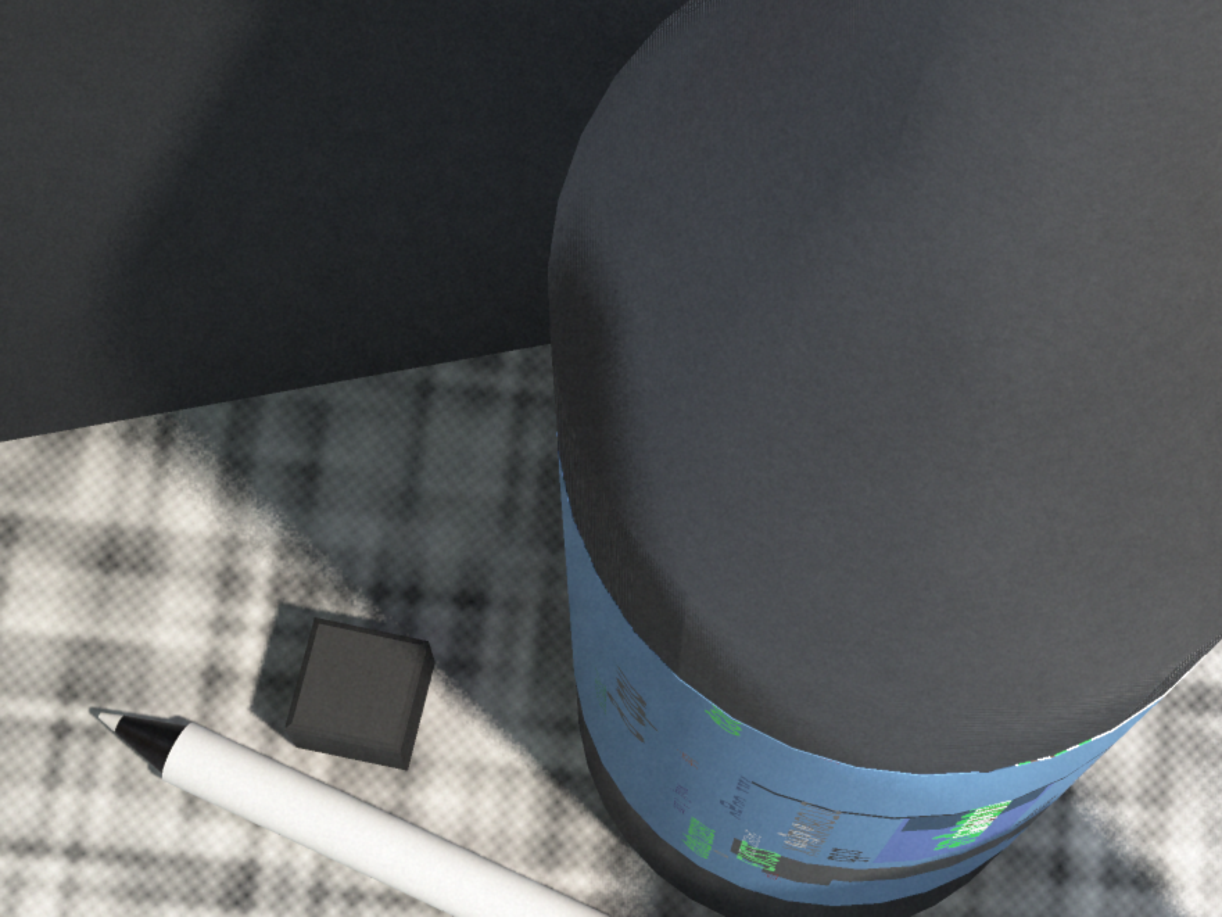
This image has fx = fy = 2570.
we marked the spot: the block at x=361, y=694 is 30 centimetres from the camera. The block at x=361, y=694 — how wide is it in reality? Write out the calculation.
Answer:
Distance ≈ 30.0 cm (given)
Endpoints: (298, 678), (422, 709)
Span in pixels = √((422 - 298)² + (709 - 678)²) = 128 px
Actual span = distance · span in pixels / focal length = 30.0 · 128 / 2570 = 1.5 cm
